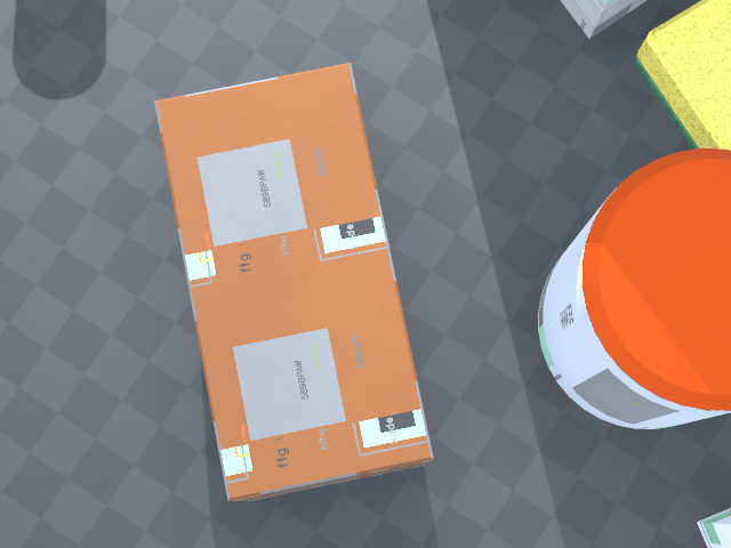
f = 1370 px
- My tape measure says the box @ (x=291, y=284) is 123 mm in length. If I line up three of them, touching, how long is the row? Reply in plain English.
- That would be 369 mm.
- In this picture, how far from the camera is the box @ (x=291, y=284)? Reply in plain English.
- The box @ (x=291, y=284) sits 405 mm from the camera.
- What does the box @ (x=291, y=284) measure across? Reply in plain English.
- In reality, the box @ (x=291, y=284) is 60 mm wide.
